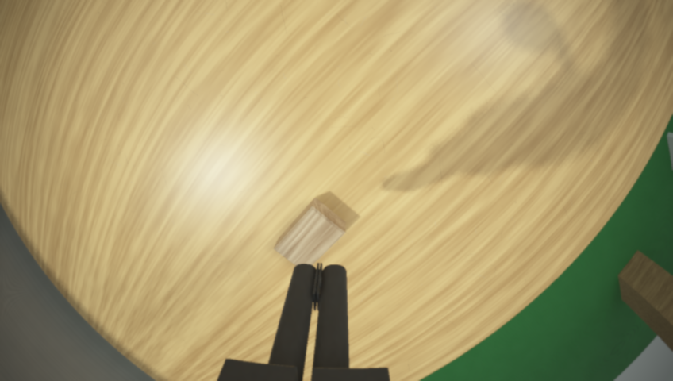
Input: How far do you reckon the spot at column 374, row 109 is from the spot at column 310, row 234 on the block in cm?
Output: 10.4 cm.
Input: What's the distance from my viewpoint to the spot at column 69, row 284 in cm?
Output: 28.1 cm.
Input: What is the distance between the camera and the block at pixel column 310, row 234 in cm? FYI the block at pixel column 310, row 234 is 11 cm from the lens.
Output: 11 cm.
